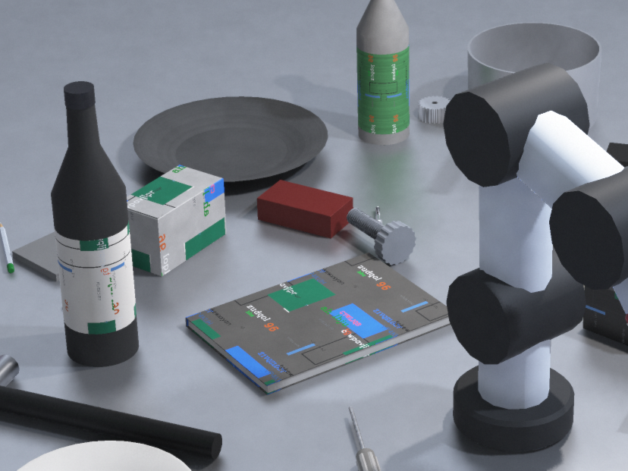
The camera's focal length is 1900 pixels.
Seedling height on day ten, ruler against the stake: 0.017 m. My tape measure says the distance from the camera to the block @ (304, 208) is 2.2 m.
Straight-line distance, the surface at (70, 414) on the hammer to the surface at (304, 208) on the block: 0.46 m.
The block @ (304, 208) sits 2.2 m from the camera.
